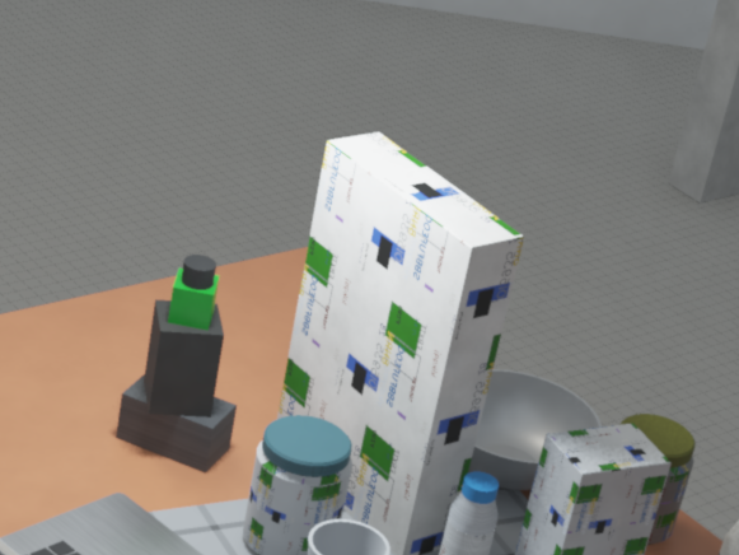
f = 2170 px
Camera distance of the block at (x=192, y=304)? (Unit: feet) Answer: 6.3
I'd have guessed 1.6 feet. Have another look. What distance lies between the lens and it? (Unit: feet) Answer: 6.3
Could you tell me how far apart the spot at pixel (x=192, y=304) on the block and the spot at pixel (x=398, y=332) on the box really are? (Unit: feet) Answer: 0.6
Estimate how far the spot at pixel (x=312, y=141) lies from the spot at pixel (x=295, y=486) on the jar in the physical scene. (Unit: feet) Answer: 8.2
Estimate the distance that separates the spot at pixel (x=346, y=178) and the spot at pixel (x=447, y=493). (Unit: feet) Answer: 1
